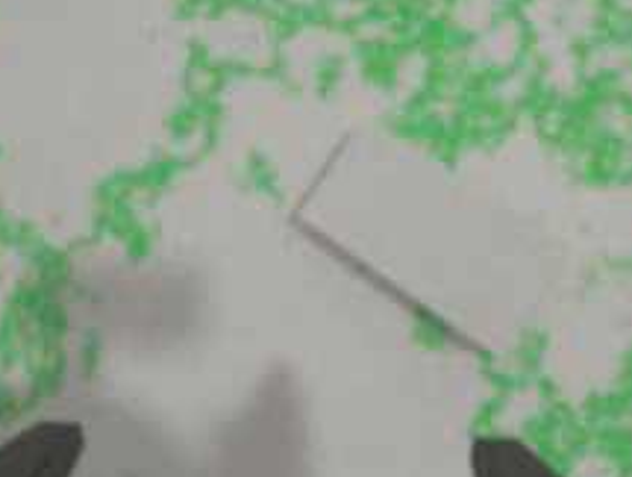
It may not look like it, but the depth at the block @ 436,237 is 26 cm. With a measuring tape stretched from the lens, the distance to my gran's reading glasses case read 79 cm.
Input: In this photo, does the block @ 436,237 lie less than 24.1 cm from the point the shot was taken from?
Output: No
